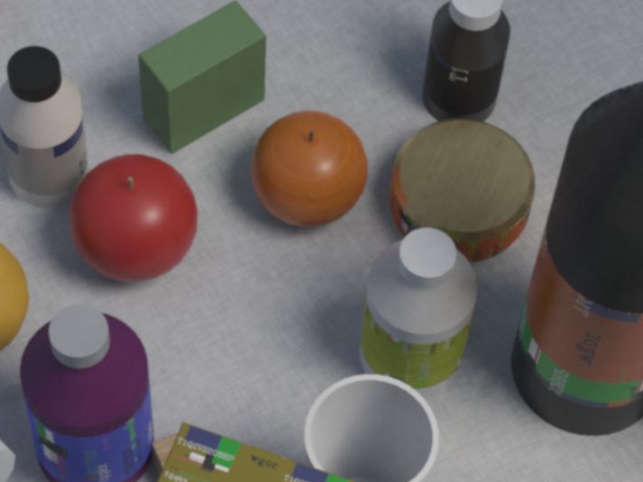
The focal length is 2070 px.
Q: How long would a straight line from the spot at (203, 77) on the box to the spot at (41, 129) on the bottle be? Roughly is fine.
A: 11 centimetres
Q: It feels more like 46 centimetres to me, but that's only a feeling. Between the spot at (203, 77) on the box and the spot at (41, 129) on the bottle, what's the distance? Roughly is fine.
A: 11 centimetres
